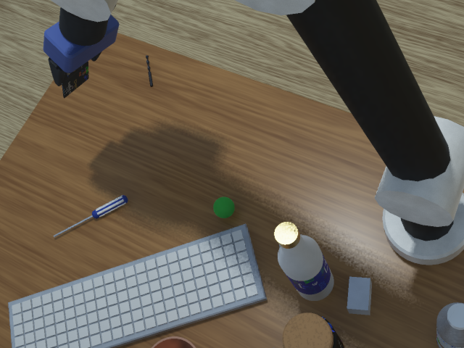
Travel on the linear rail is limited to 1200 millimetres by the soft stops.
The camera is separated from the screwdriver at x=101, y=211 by 1195 millimetres.
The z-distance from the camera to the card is 1073 millimetres.
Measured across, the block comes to 32 millimetres.
